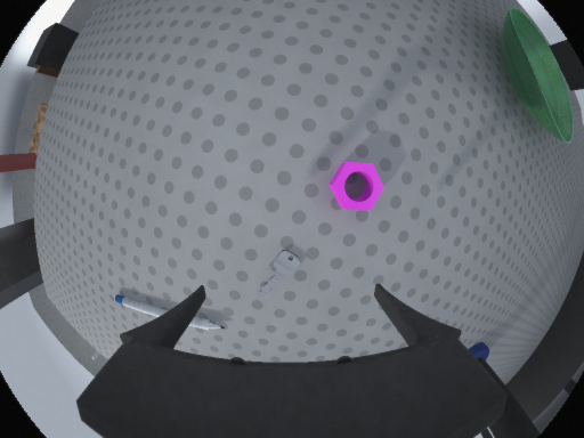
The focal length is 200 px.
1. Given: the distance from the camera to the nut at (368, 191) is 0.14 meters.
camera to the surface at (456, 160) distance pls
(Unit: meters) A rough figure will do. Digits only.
0.14
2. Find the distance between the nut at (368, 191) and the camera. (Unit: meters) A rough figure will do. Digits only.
0.14
